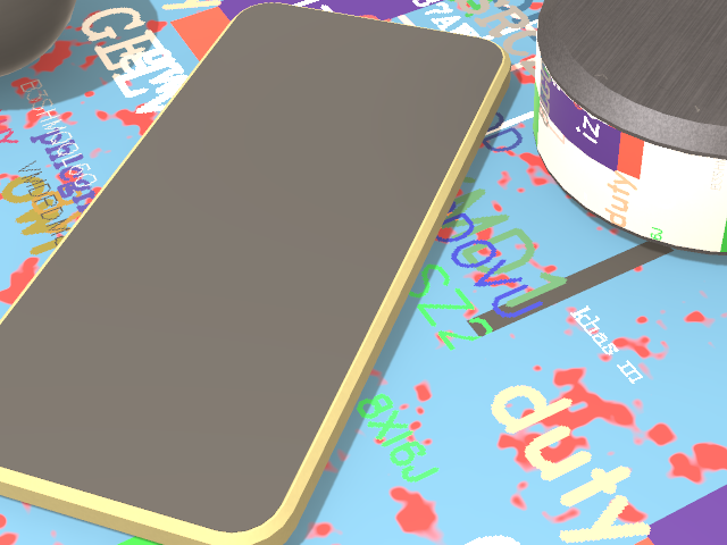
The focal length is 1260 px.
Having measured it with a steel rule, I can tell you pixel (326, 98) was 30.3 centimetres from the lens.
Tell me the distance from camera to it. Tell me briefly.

30.3 centimetres.

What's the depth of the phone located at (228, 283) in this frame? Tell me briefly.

The depth is 26.1 centimetres.

